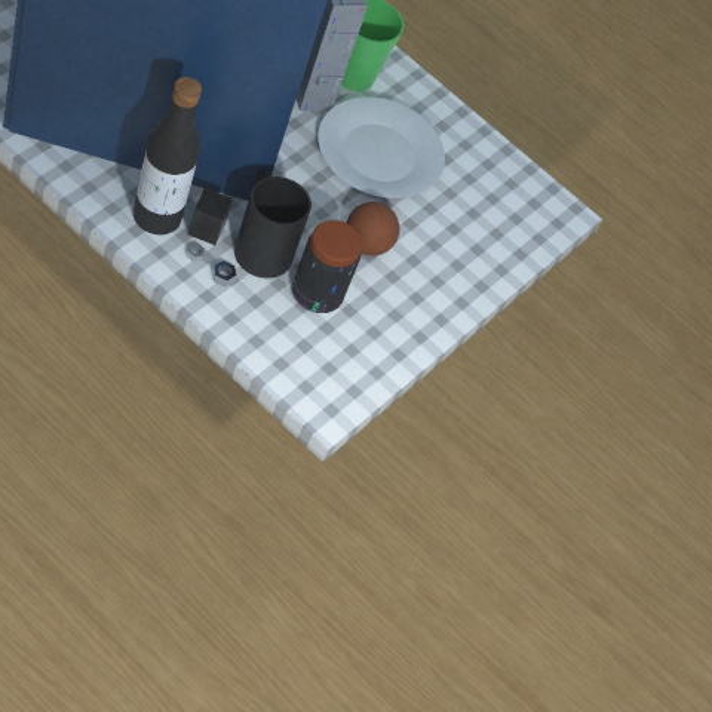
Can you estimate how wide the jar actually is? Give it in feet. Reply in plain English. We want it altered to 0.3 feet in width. Around 0.2 feet, I'd say.
